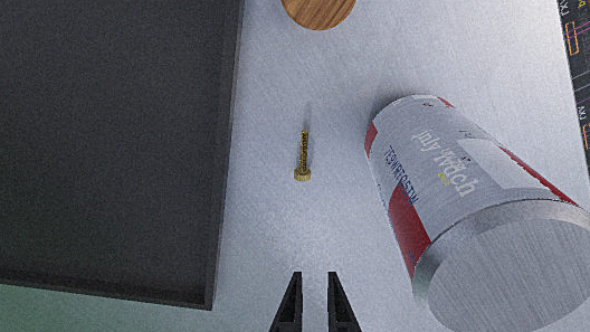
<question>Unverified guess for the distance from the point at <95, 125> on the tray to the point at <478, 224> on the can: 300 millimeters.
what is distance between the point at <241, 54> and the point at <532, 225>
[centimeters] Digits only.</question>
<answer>16.5</answer>
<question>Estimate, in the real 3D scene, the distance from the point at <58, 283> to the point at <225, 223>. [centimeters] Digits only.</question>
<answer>15.4</answer>
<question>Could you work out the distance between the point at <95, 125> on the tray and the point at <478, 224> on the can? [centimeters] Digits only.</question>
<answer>22.5</answer>
